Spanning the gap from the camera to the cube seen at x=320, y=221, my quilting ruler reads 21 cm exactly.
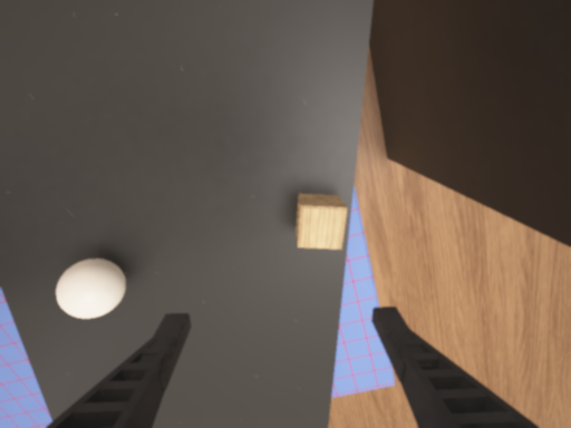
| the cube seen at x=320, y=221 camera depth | 21 cm |
